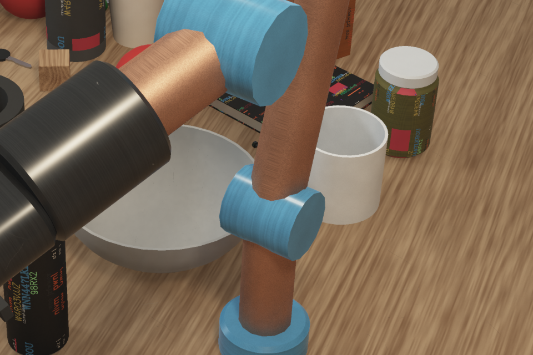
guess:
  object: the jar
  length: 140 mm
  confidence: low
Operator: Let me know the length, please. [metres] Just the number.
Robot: 0.11
